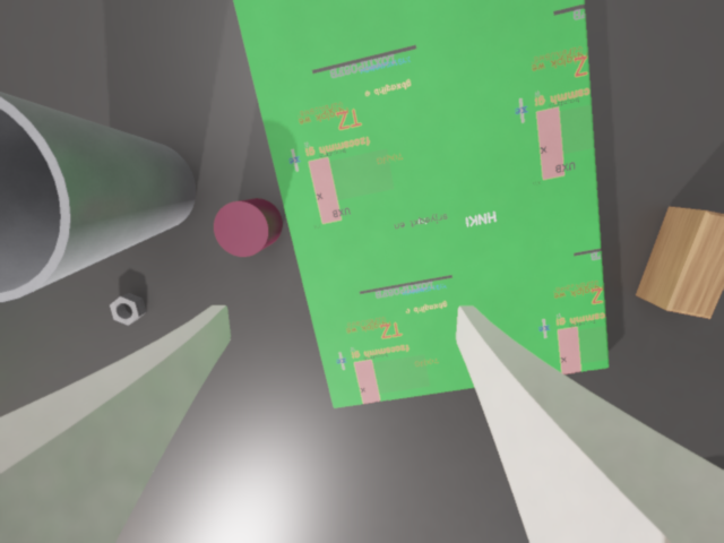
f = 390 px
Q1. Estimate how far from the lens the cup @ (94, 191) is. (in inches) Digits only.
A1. 5.4

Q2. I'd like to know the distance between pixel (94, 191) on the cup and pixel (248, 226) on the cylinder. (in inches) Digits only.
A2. 2.9

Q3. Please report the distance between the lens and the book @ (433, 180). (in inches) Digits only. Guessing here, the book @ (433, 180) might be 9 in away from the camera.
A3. 8.2

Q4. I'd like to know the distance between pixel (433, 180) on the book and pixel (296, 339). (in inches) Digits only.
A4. 5

